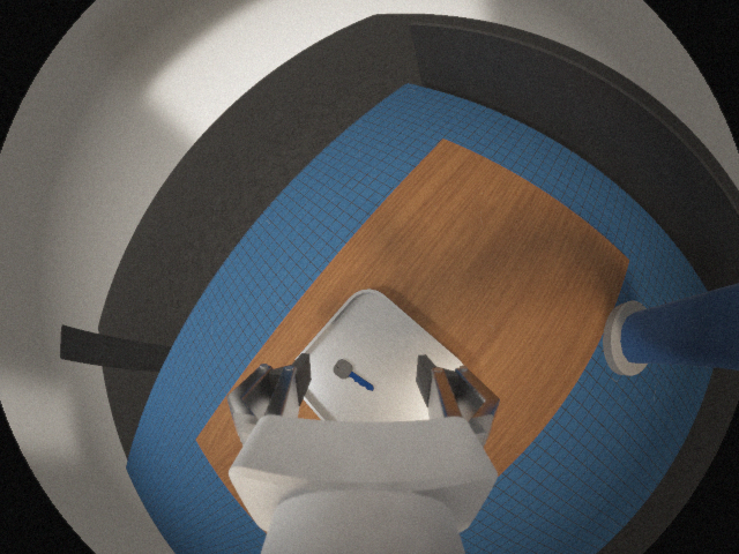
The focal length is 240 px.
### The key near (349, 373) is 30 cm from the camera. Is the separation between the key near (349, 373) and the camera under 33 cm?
yes

